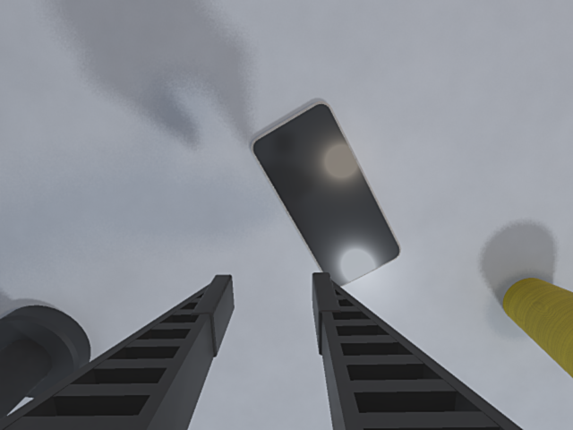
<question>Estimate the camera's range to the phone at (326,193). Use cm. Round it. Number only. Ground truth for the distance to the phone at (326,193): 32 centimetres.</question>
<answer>32</answer>
